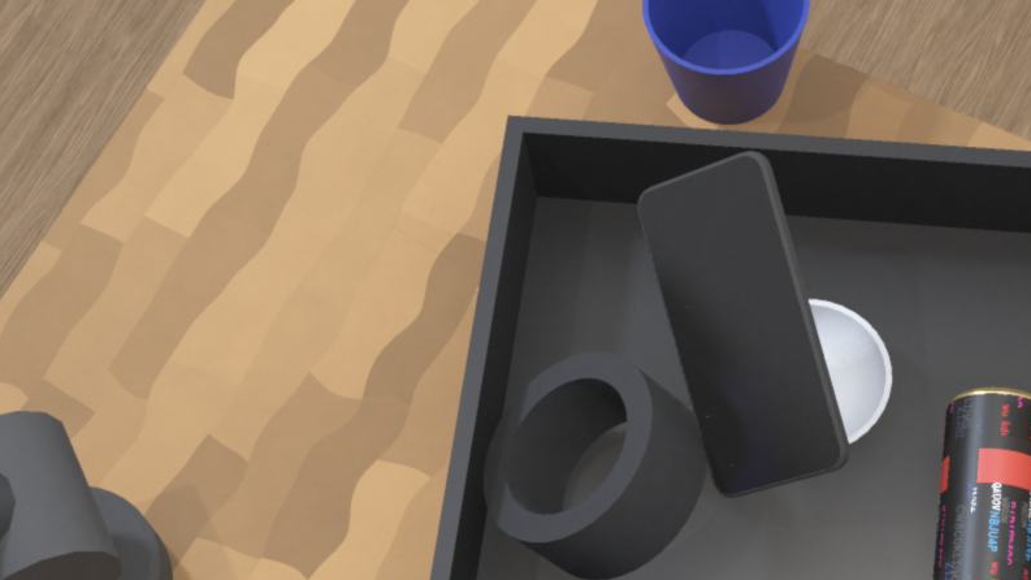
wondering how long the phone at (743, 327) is Around 161 mm.
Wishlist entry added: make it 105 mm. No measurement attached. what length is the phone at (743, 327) Around 161 mm.
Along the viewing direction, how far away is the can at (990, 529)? Around 1103 mm.
